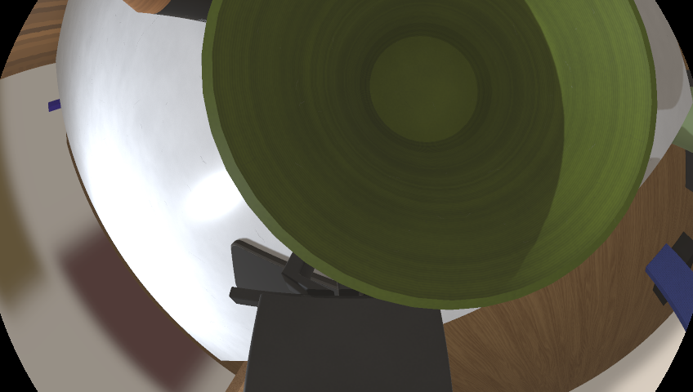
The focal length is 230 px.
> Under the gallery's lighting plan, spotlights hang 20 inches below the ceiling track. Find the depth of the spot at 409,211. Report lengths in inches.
2.4 inches
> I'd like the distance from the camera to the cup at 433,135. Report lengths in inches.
4.3 inches
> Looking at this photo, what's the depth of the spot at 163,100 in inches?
5.8 inches
